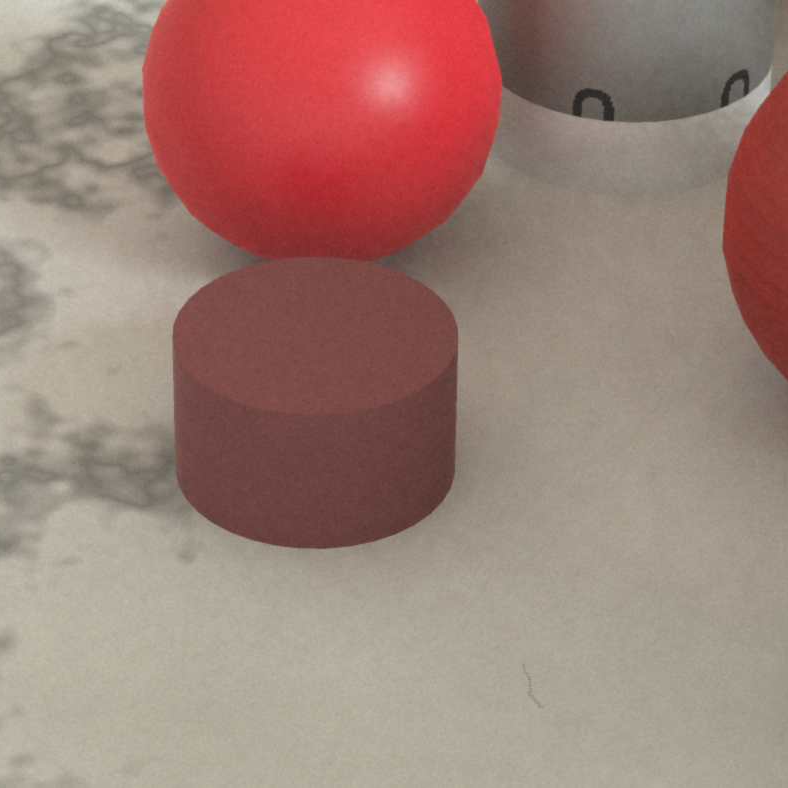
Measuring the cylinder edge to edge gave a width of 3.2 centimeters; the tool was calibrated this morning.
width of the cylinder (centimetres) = 3.2
